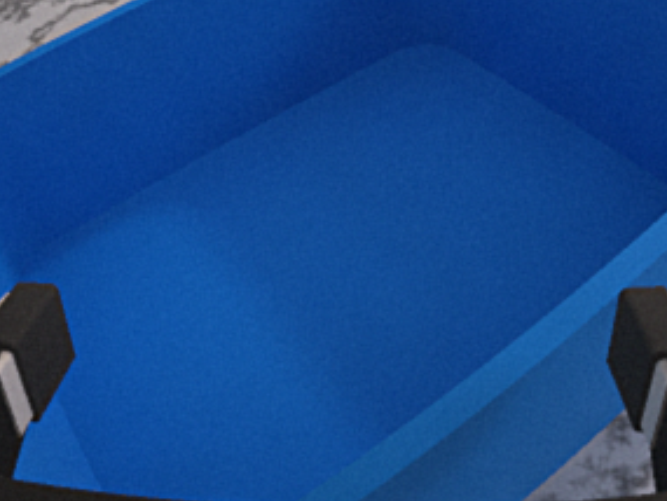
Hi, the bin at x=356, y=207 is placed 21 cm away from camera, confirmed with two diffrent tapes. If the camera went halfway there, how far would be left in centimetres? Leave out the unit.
10.5
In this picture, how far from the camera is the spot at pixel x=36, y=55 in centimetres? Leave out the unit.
18.2
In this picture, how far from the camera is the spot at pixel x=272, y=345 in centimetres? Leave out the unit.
18.4
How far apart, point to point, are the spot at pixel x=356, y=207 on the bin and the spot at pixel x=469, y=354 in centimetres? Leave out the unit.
5.9
